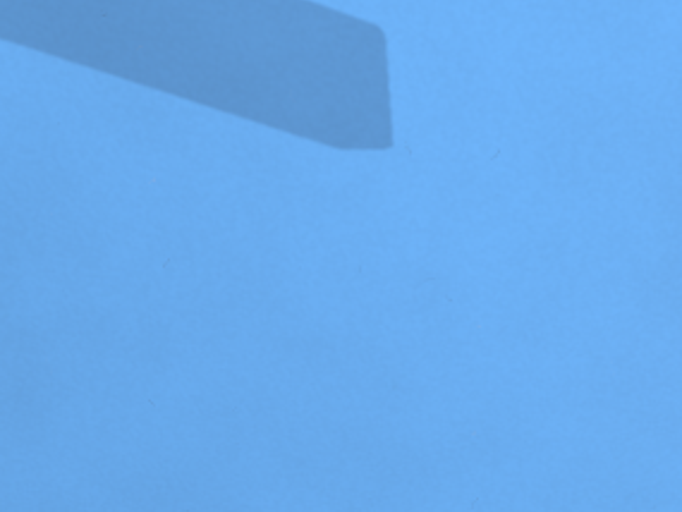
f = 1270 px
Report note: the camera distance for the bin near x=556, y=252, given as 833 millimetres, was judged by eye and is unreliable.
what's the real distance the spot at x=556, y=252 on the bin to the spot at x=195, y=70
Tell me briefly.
47 millimetres

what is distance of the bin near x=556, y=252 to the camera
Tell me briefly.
Approximately 153 millimetres.

